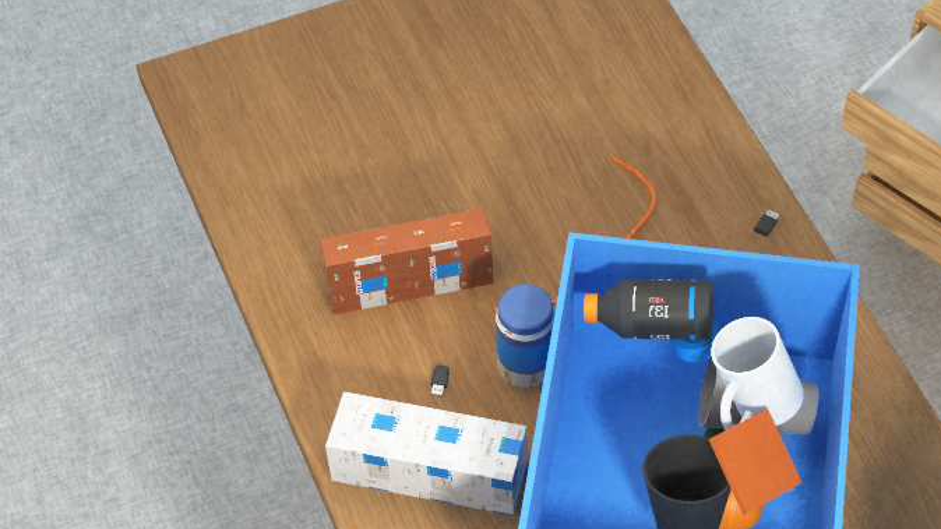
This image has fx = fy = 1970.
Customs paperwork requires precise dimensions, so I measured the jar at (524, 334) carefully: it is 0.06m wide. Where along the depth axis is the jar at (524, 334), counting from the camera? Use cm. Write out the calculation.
Actual size = 6.0 cm (as stated)
Endpoints: (496, 331), (549, 340)
Size in pixels = sqrt((549 - 496)^2 + (340 - 331)^2) = 54 px
Depth = focal length * actual size / size in pixels = 1970 * 6.0 / 54 = 218.9 cm
